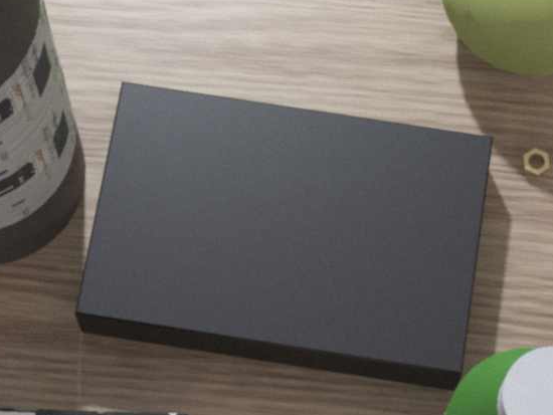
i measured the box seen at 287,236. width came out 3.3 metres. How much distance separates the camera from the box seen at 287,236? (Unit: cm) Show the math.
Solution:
3.3 metres can't be right, so I'll go by the picture.
Real size ≈ 9.7 cm
Edges: (265, 361), (304, 108)
Apparent size = √((304 − 265)² + (361 − 108)²) = 256 px
Focal length ≈ 1820 px
Distance = focal length × real size ÷ apparent size = 1820 × 9.7 ÷ 256 = 69.0 cm
